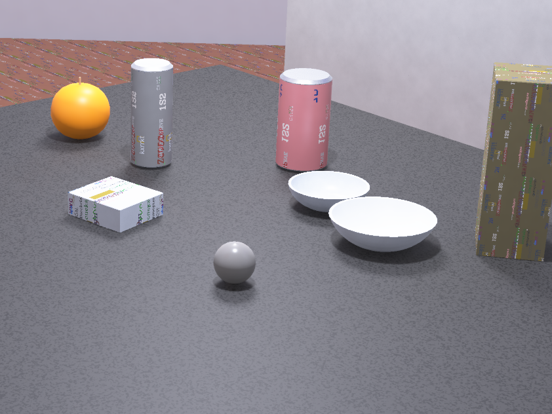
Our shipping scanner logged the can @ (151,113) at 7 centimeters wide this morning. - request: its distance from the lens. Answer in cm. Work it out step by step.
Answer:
Real span = 7.0 cm (your figure)
Endpoints: (130, 113), (172, 113)
Apparent span = 172 − 130 = 42 px
Focal length ≈ 1220 px
Distance from the camera = focal length × real span / apparent span = 1220 × 7.0 / 42 = 203.3 cm
